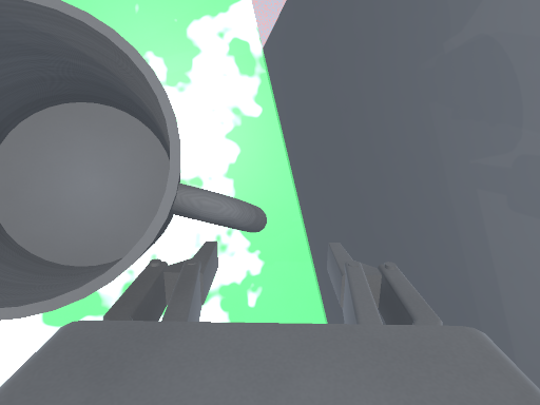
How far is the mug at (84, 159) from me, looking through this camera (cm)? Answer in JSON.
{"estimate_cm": 15.5}
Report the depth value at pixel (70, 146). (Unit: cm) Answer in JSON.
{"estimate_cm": 15.4}
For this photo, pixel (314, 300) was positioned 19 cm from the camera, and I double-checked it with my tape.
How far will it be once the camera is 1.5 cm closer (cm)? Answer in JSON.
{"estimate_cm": 17.5}
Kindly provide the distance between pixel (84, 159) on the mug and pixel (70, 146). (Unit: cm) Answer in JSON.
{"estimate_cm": 0.9}
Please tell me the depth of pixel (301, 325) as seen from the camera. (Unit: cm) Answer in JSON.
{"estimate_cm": 7.7}
